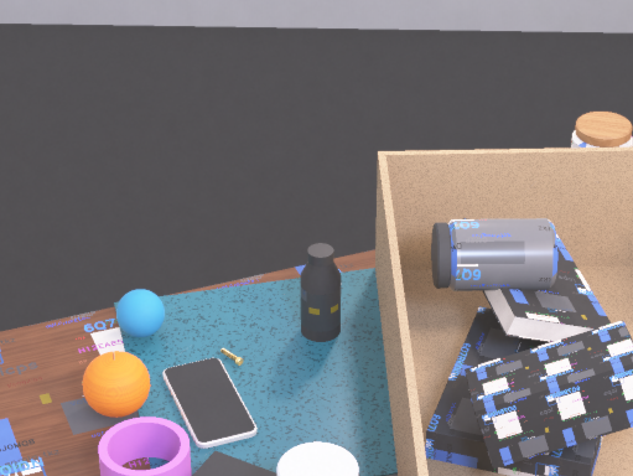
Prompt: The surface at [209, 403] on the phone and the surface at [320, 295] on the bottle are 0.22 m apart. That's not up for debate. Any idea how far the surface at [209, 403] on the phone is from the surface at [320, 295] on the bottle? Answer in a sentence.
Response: No need to estimate: it's 0.22 m.

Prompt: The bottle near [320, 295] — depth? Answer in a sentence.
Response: It's 2.26 m away.

